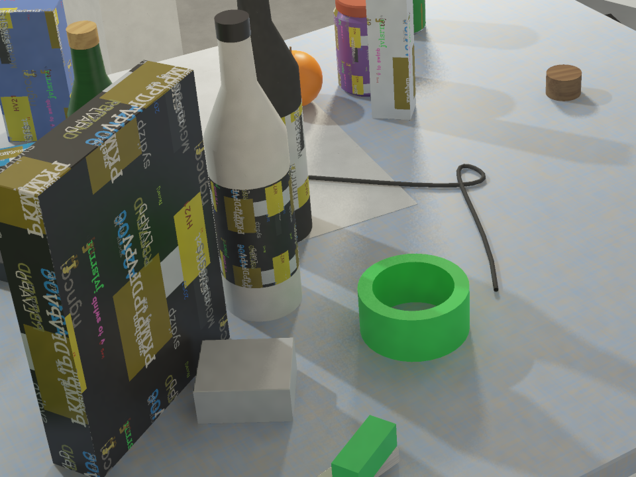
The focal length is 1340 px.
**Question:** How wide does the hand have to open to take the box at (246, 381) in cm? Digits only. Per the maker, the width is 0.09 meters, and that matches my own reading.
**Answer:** 9

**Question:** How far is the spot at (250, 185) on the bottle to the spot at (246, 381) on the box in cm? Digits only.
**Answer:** 18.2

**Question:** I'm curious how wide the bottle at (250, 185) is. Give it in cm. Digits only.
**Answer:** 7.7

